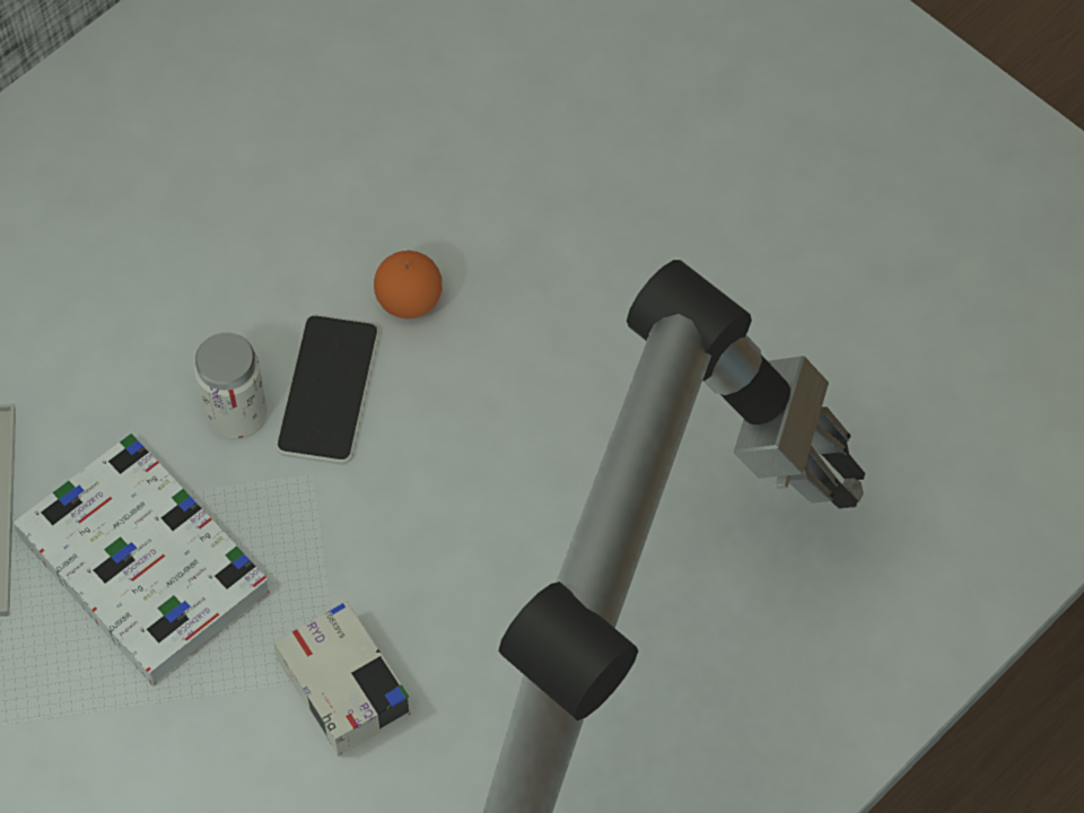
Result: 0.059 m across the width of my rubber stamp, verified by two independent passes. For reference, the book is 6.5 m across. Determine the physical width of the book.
6.5 m can't be right. It looks like about 0.14 m.

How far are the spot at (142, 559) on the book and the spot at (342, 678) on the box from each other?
0.23 m.

